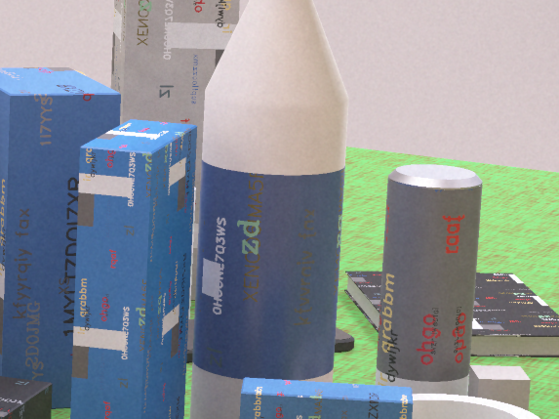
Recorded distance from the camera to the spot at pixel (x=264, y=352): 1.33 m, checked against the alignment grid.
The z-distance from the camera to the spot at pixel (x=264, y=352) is 1.33 m.
